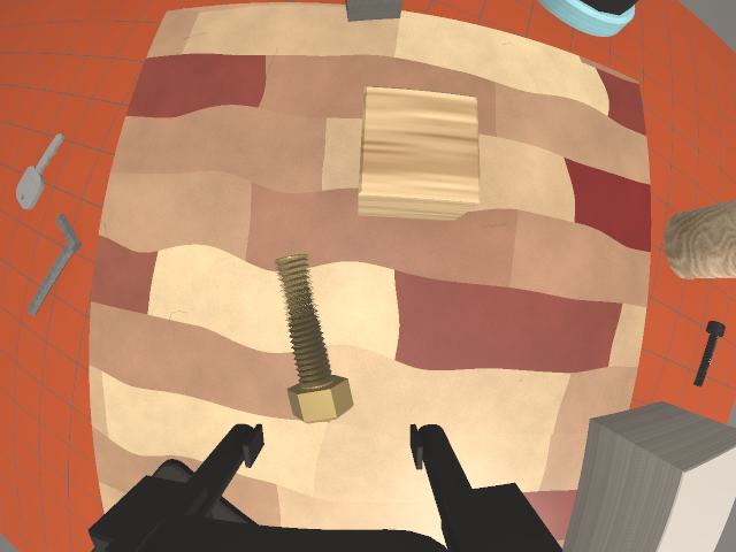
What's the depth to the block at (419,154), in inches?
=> Around 5.1 inches.
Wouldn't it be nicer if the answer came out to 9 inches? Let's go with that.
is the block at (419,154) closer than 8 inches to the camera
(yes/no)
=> Yes.
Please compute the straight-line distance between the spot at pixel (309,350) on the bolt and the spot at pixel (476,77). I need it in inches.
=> Around 6.6 inches.
